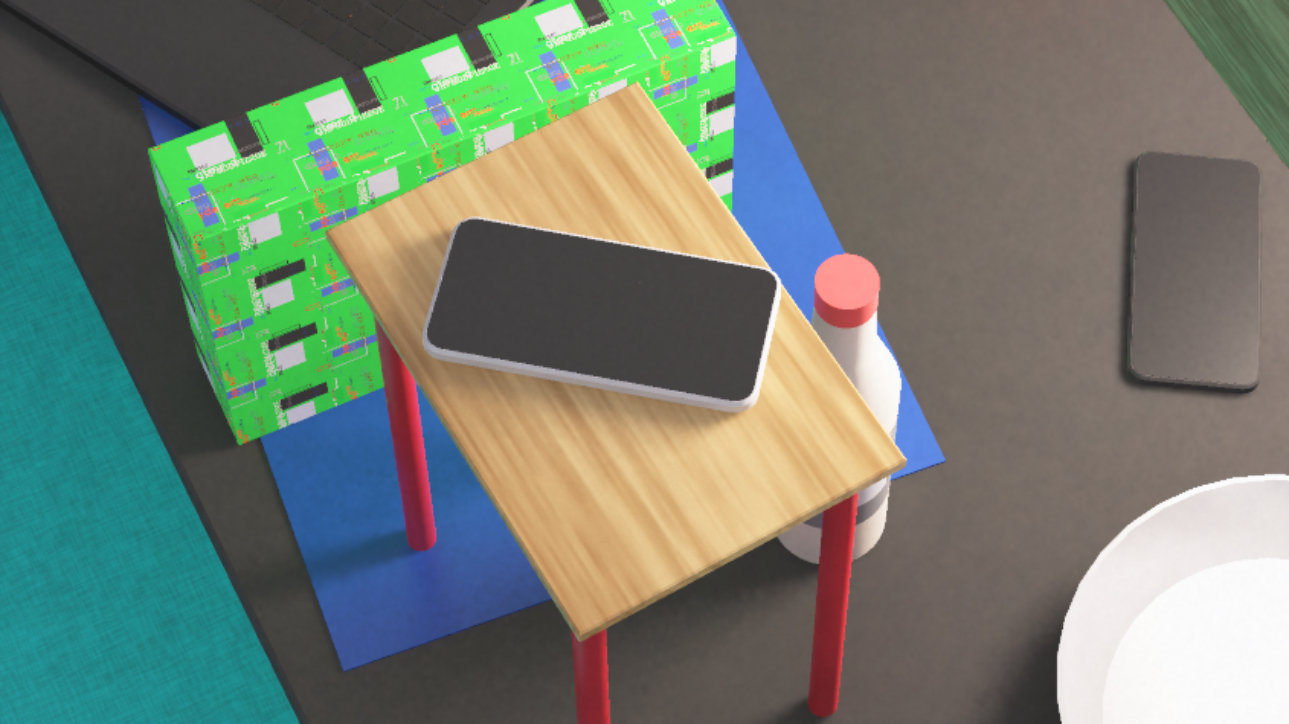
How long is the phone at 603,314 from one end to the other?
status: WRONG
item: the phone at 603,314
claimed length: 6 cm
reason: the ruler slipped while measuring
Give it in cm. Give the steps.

Depth: about 142.0 cm
Edge pixels: (437, 284), (769, 343)
Apparent size = sqrt((769 - 437)^2 + (343 - 284)^2) = 337 px
Focal length: about 3250 px
Real size = depth * apparent size / focal length = 142.0 * 337 / 3250 = 14.7 cm
